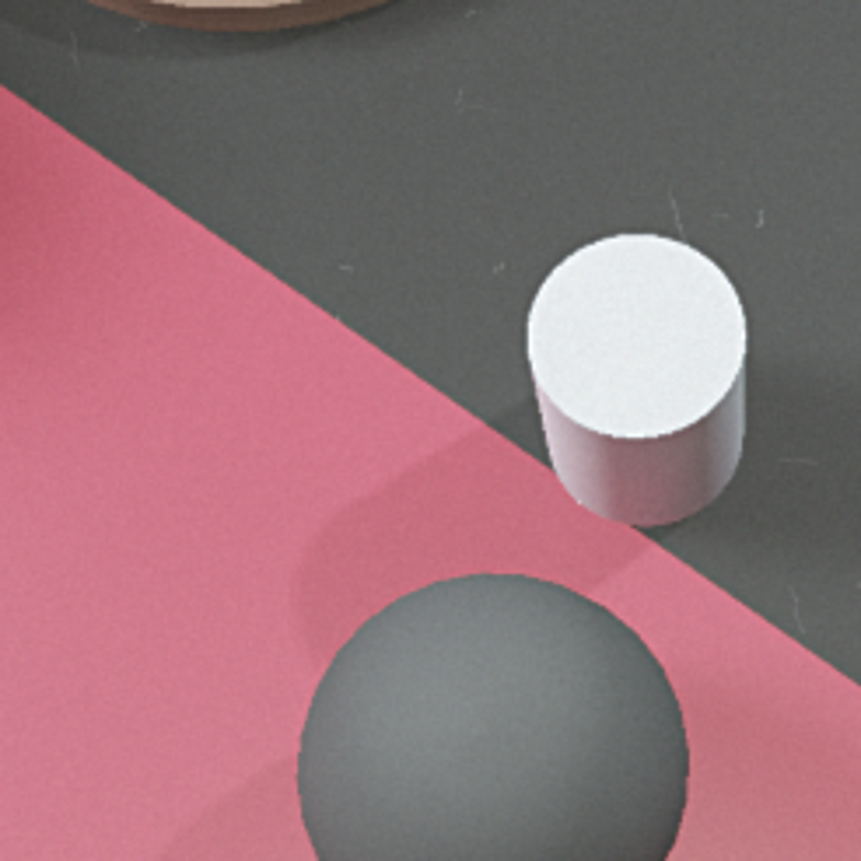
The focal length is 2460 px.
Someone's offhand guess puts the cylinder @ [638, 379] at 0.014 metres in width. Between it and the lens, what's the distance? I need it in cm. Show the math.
Physical span ≈ 3.0 cm
Endpoints: (537, 379), (743, 379)
Apparent span = 743 − 537 = 206 px
Depth = focal length × physical span / apparent span = 2460 × 3.0 / 206 = 35.8 cm
